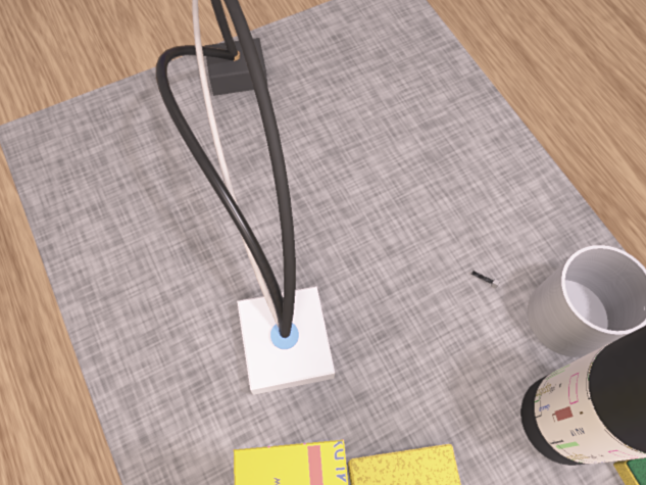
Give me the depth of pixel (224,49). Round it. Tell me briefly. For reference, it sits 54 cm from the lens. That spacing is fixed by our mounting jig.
54 cm, as you mentioned.
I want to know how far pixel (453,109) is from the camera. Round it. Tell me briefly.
The depth is 57 cm.
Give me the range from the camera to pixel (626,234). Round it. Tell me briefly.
It's 124 cm away.
